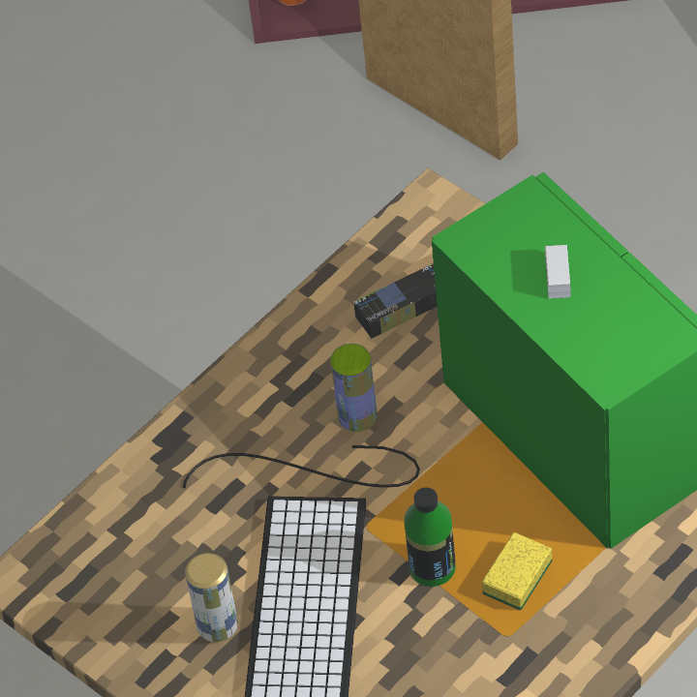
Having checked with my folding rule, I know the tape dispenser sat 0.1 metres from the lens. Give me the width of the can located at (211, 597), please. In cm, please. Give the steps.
Depth ≈ 381.5 cm
Opposite edges: (190, 601), (231, 593)
Apparent size = √((231 - 190)² + (601 - 593)²) = 42 px
Focal length ≈ 3030 px
Physical size = depth · apparent size / focal length = 381.5 · 42 / 3030 = 5.3 cm
